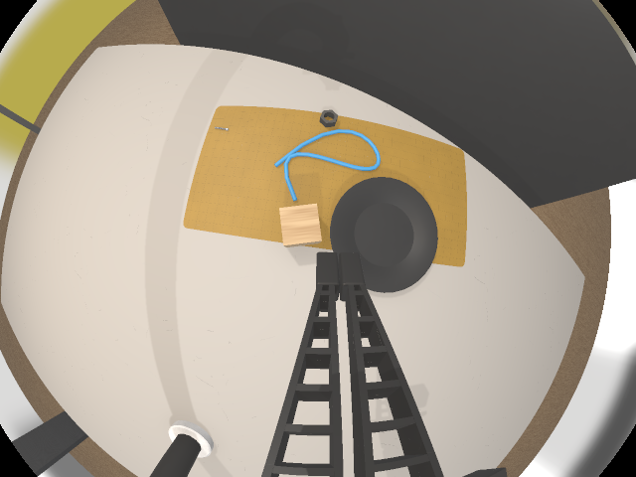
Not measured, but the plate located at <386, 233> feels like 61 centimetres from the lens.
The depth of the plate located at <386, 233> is 32.5 centimetres.
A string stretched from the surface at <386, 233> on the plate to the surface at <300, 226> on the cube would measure 13.1 centimetres.
